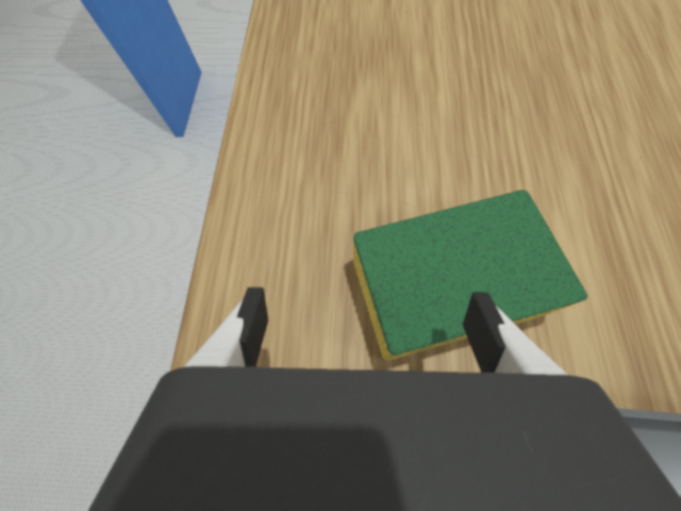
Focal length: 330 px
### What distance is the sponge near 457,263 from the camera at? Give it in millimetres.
Roughly 183 millimeters

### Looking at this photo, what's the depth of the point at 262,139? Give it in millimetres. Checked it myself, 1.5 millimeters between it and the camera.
I think there's been a mix-up: it looks like 273 millimeters, not 1.5 millimeters.

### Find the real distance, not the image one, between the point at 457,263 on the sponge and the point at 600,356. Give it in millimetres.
Roughly 112 millimeters

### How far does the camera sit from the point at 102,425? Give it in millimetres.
Roughly 874 millimeters

